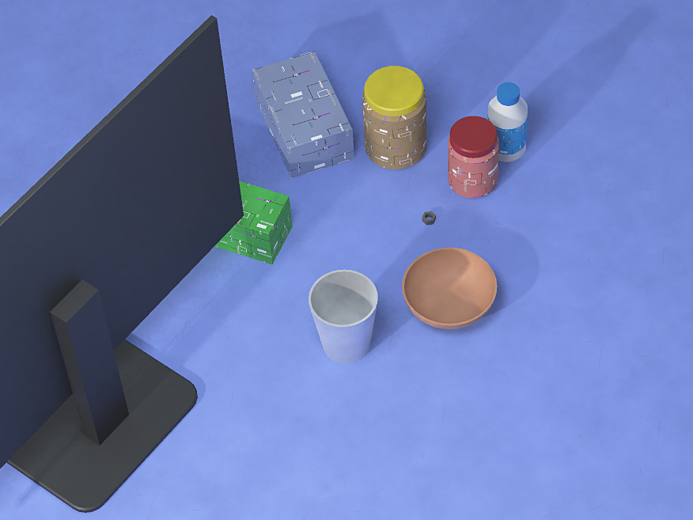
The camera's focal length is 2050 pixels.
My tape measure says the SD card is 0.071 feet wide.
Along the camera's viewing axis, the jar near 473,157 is 8.7 feet out.
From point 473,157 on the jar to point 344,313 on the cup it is 0.9 feet.
